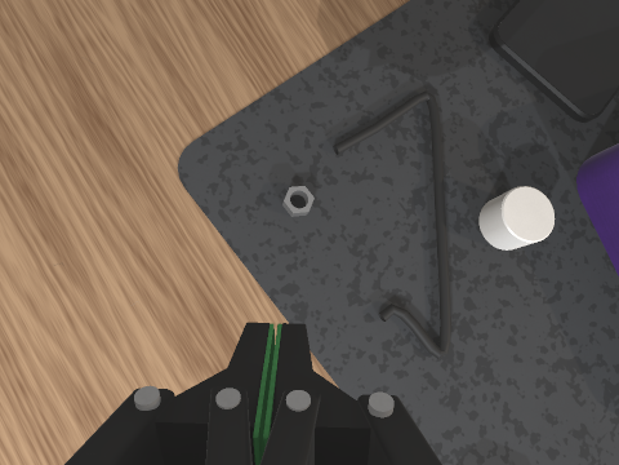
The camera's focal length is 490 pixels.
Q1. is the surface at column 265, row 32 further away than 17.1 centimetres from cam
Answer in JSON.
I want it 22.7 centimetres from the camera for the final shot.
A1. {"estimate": true}

